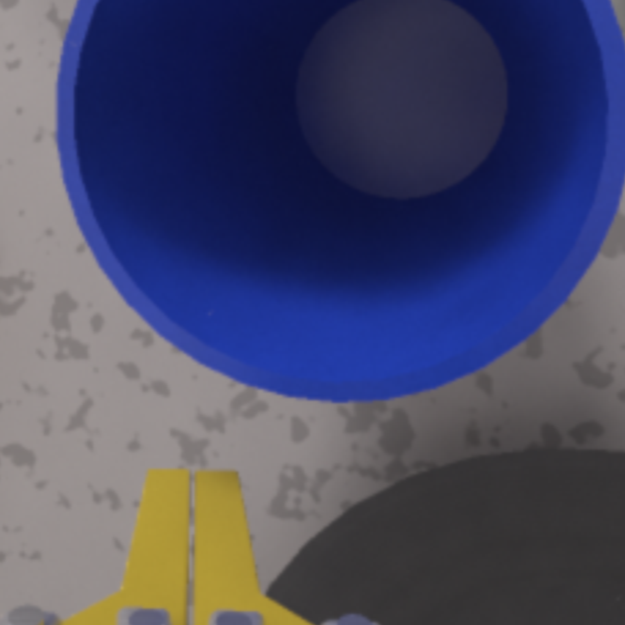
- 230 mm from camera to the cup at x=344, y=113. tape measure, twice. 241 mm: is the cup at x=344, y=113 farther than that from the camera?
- no
